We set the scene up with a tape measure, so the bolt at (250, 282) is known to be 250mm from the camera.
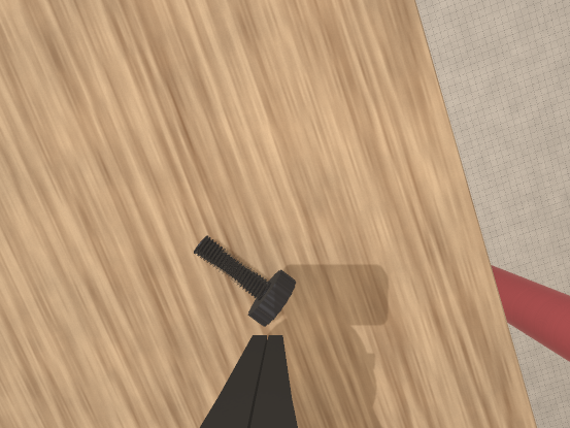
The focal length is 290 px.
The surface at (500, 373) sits 284mm from the camera.
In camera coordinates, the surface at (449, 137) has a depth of 266mm.
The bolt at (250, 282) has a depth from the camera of 250mm.
